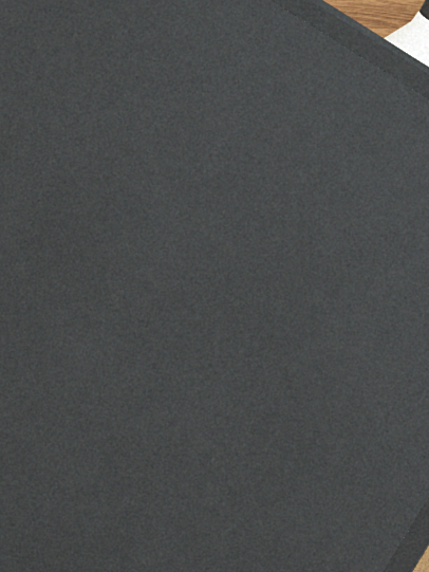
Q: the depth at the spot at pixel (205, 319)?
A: Around 107.7 centimetres.
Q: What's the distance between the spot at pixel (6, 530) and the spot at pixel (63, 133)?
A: Around 16.8 centimetres.
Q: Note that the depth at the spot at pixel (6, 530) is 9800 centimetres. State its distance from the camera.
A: That 9800 centimetres doesn't fit this picture. I'd estimate 112.4 centimetres.
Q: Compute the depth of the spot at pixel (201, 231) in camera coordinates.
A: Around 107.1 centimetres.
